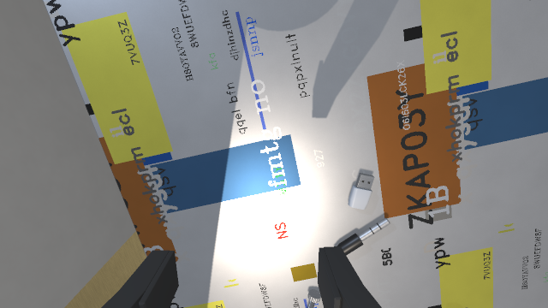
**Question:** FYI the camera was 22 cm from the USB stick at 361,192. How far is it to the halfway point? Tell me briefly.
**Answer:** That comes to 11 cm.

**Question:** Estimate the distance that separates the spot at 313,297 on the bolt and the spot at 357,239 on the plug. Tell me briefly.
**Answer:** Straight line: 7.2 cm.

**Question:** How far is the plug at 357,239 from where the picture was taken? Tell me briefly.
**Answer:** It's 23 cm away.

